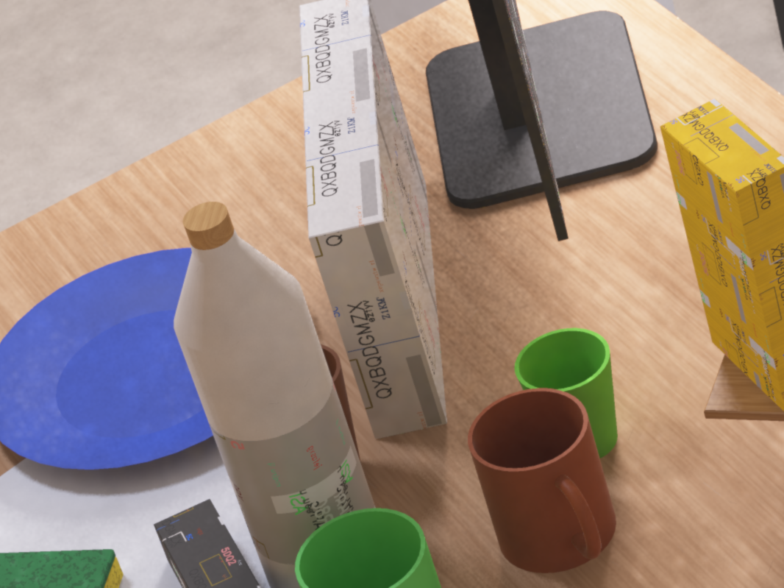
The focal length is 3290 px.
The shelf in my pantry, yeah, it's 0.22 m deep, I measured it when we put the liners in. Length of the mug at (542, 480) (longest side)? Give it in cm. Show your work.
Depth: about 223.4 cm
Endpoints: (517, 392), (567, 569)
Span in the image = sqrt((567 - 517)^2 + (569 - 392)^2) = 184 px
True span = depth * span in the image / focal length = 223.4 * 184 / 3290 = 12.5 cm
